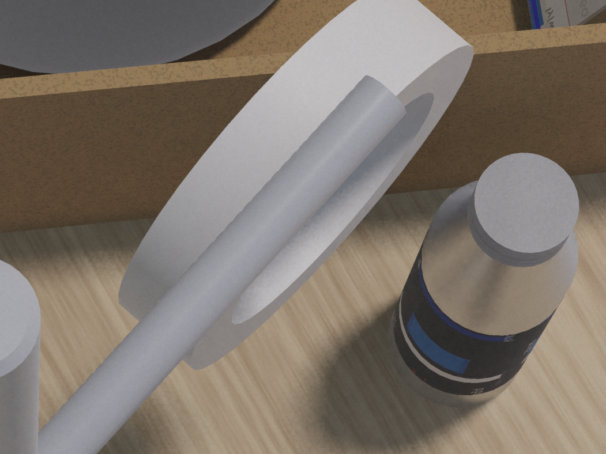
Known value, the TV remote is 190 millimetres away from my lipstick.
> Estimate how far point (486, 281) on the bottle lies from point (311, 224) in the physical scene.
about 91 millimetres
